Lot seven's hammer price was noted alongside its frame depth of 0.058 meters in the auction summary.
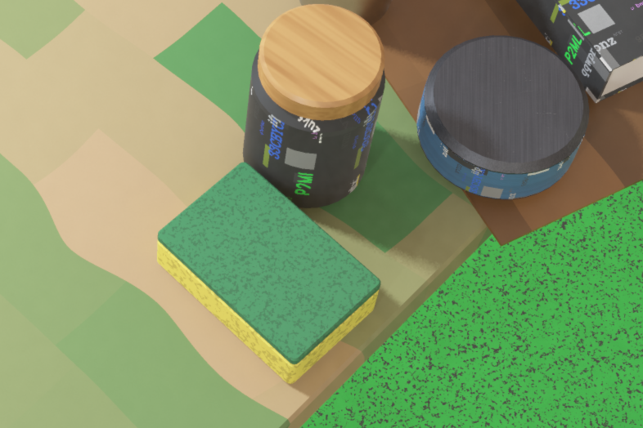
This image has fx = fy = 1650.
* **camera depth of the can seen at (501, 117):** 0.846 meters
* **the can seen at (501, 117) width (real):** 0.083 meters
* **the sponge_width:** 0.067 meters
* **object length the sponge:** 0.099 meters
